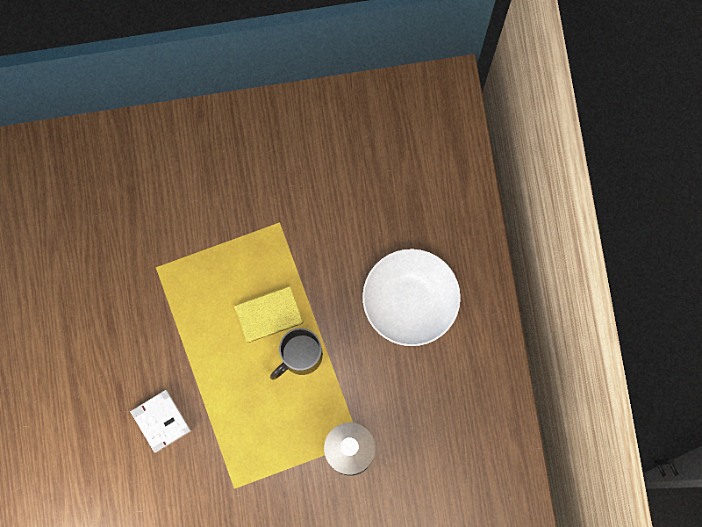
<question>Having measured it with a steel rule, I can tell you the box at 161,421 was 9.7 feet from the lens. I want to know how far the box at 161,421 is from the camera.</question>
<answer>9.7 feet</answer>
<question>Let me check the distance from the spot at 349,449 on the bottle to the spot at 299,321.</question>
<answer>1.3 feet</answer>
